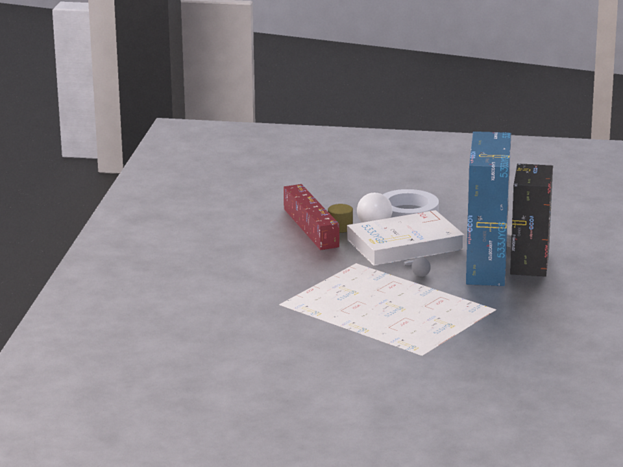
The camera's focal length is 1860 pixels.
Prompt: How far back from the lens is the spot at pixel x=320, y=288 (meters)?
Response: Approximately 3.18 m

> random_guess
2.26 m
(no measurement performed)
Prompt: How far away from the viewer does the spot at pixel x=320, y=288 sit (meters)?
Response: Approximately 3.18 m

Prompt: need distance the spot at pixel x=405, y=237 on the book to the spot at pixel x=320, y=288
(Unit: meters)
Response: Approximately 0.21 m

